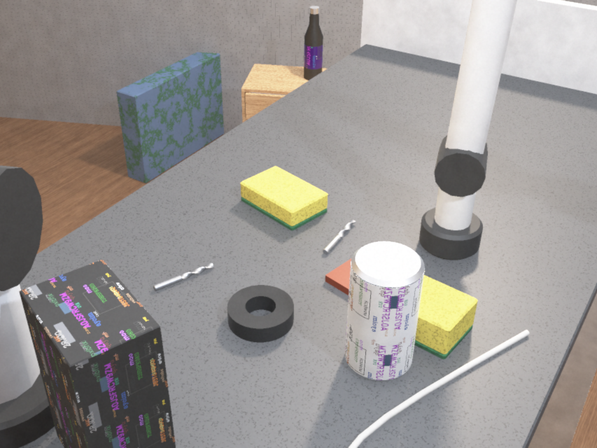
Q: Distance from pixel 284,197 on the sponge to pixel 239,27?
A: Just about 210.8 cm.
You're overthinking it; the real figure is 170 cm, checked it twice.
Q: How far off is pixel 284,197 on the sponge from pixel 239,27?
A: It's 170 cm, as stated.
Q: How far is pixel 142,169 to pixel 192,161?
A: I get 143.1 cm.
